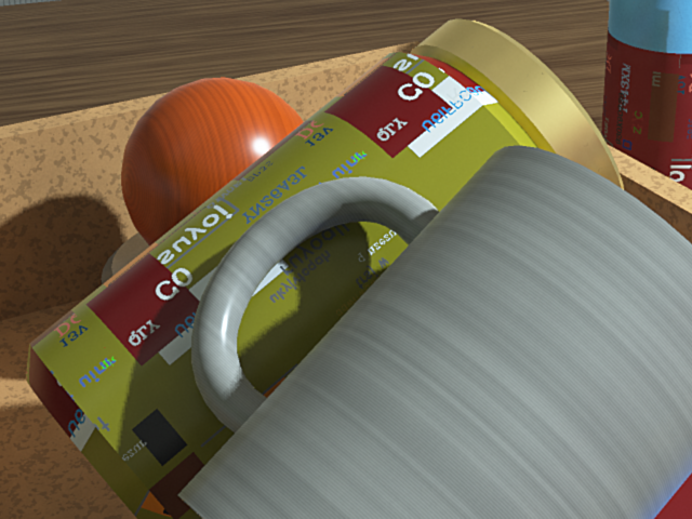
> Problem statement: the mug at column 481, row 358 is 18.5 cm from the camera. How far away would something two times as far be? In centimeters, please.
37
